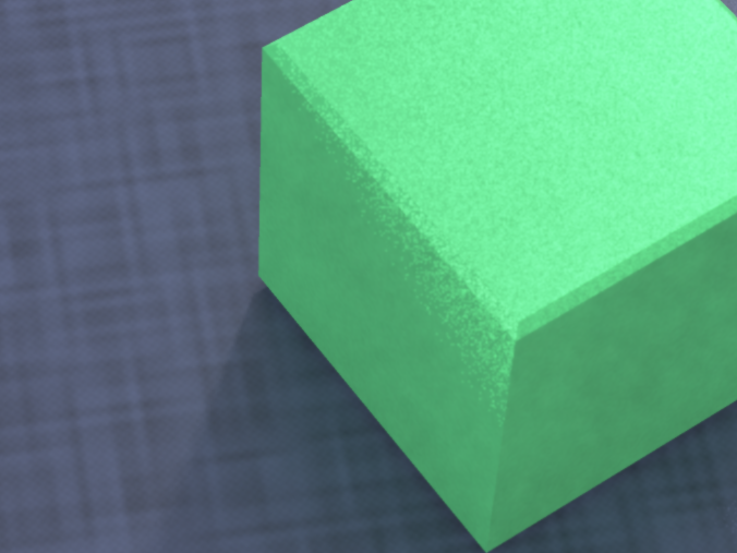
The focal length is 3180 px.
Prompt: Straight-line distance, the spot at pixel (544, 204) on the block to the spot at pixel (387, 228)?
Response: roughly 1.8 cm

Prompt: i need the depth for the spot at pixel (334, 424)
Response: roughly 37.1 cm

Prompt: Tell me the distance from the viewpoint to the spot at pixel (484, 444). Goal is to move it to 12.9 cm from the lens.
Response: roughly 34.6 cm

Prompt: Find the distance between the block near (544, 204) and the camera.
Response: roughly 33.4 cm

